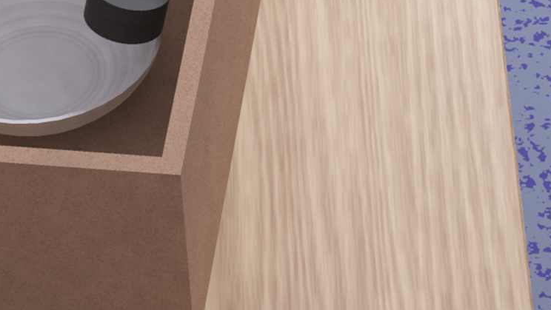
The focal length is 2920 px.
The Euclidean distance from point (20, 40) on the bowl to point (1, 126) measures 0.12m.
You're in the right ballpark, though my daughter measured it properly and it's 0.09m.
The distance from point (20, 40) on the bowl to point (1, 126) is 0.09m.
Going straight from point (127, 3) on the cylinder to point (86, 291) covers 0.16m.
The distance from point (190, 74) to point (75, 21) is 0.2m.
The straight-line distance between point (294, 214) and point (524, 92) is 0.77m.
